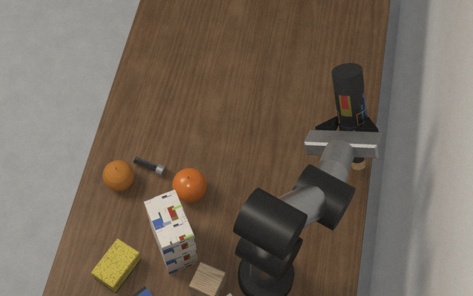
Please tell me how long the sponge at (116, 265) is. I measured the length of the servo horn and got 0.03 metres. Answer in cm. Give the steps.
Distance ≈ 137.2 cm
Edges: (102, 284), (130, 246)
Span in the image = √((130 − 102)² + (284 − 246)²) = 47 px
Focal length ≈ 700 px
Real span = distance × span in the image / focal length = 137.2 × 47 / 700 = 9.2 cm
